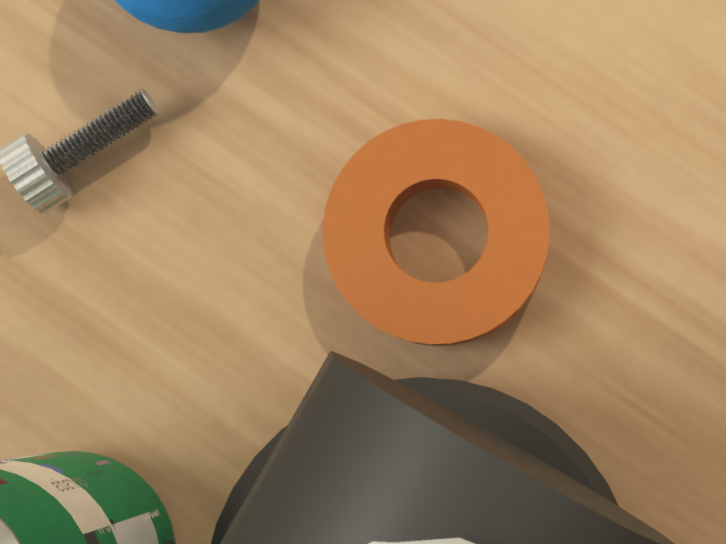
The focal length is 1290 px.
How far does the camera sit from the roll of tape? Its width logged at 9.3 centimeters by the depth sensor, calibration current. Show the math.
Actual size ≈ 9.3 cm (given)
Endpoints: (329, 196), (543, 267)
Size in pixels = √((543 − 329)² + (267 − 196)²) = 225 px
Distance = focal length × actual size ÷ size in pixels = 1290 × 9.3 ÷ 225 = 53.3 cm
